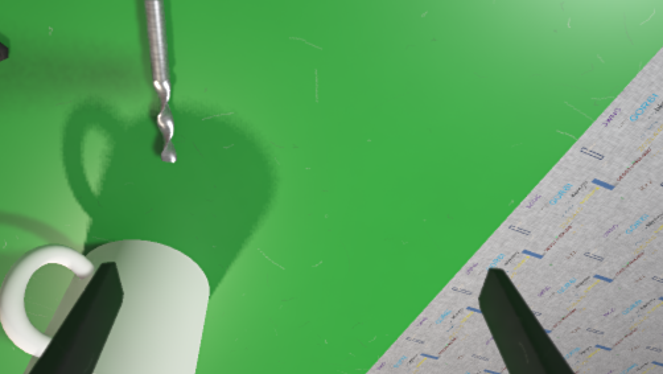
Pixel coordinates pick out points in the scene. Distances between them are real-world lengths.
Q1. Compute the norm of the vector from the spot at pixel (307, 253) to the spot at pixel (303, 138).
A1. They're about 83 mm apart.

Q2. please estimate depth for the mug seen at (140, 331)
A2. It's roughly 216 mm from the lens.

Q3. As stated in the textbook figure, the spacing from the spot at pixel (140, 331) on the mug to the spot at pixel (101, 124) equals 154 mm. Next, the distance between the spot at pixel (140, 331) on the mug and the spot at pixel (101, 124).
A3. 154 mm

